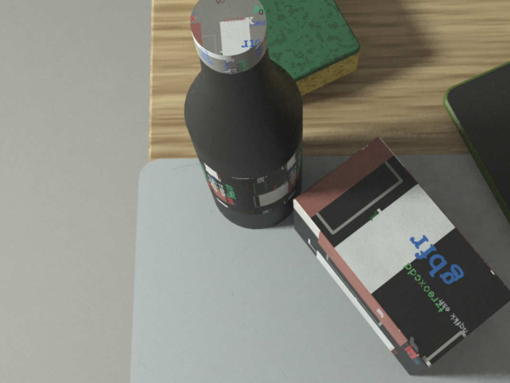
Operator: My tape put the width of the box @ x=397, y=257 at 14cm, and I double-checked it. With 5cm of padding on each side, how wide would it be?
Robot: 24cm.
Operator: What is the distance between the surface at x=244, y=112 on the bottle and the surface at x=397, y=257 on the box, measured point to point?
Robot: 16.3cm.
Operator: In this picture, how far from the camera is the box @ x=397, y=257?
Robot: 53.7cm.
